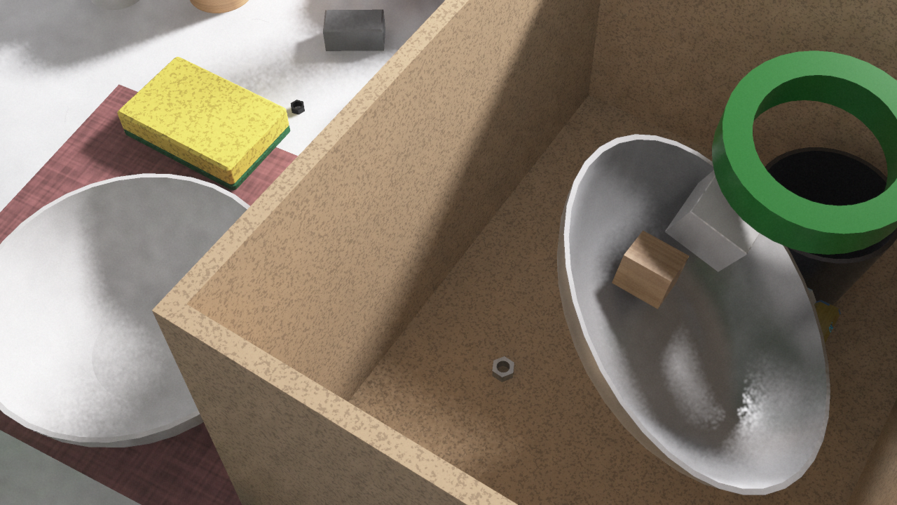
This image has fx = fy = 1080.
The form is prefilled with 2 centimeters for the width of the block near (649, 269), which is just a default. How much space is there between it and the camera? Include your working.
Physical size ≈ 2.9 cm
Edge pixels: (624, 254), (675, 283)
Apparent size = sqrt((675 - 624)^2 + (283 - 254)^2) = 59 px
Depth = focal length * physical size / apparent size = 1080 * 2.9 / 59 = 53.1 cm
